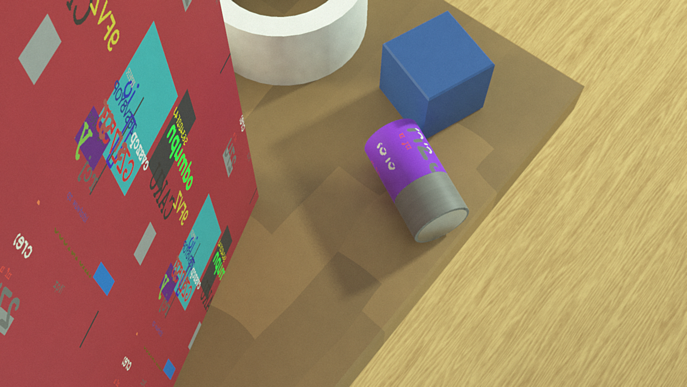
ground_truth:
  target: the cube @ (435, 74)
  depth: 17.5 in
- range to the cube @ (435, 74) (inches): 17.5
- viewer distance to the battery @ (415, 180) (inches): 16.9
